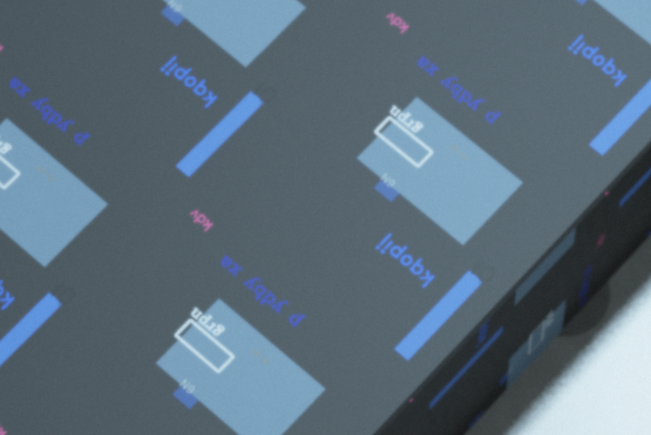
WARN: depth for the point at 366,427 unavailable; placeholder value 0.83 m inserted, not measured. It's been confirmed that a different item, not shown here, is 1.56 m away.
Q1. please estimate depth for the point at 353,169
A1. 0.614 m.

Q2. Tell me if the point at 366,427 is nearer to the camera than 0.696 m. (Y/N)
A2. Y.

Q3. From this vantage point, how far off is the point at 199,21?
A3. 0.627 m.

